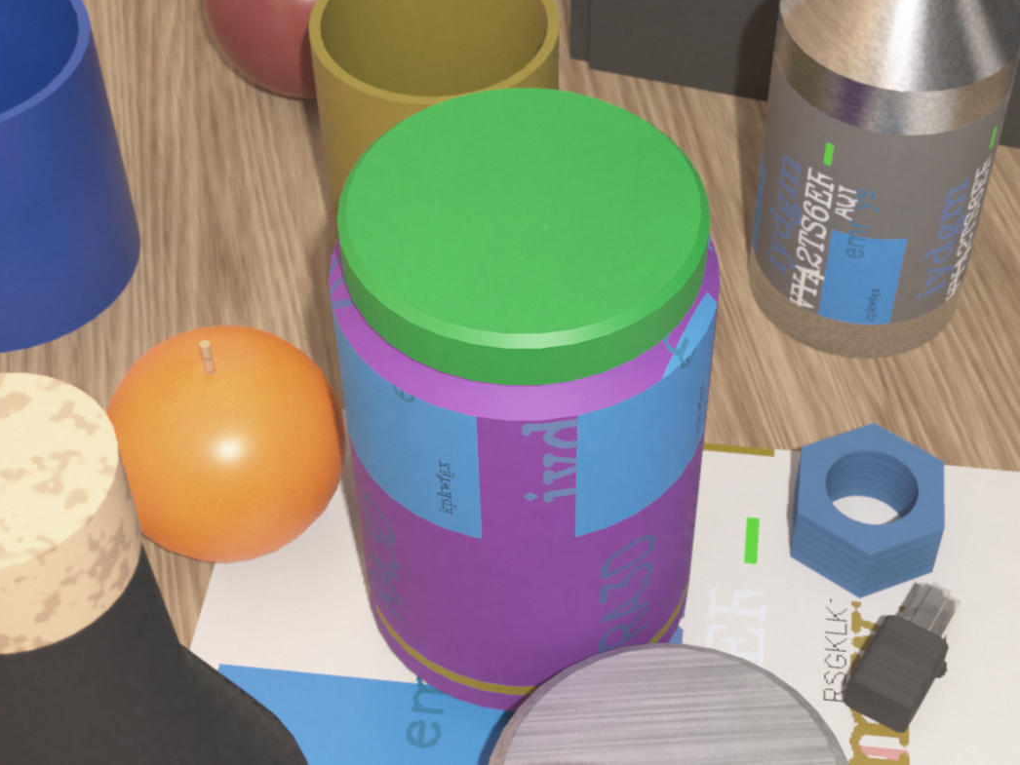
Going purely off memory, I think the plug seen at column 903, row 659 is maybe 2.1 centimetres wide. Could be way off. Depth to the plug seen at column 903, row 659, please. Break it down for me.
Physical span ≈ 1.8 cm
Endpoints: (874, 635), (939, 671)
Apparent span = √((939 − 874)² + (671 − 635)²) = 74 px
Focal length ≈ 1830 px
Depth = focal length × physical span ÷ apparent span = 1830 × 1.8 ÷ 74 = 44.5 cm
